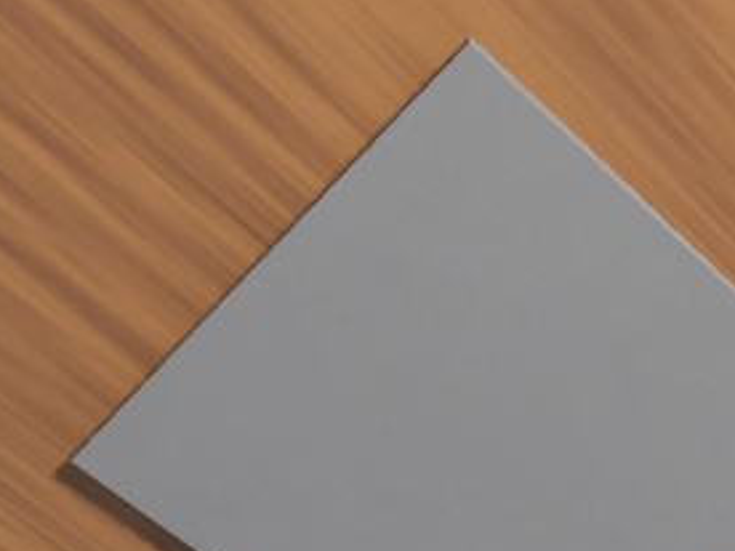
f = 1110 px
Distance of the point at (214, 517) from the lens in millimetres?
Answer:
roughly 199 mm
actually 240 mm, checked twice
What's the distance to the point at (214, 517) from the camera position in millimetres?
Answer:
240 mm
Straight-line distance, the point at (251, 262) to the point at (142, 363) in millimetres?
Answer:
roughly 33 mm
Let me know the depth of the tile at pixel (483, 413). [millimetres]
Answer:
roughly 222 mm
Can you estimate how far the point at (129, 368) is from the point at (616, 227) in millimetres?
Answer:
roughly 103 mm
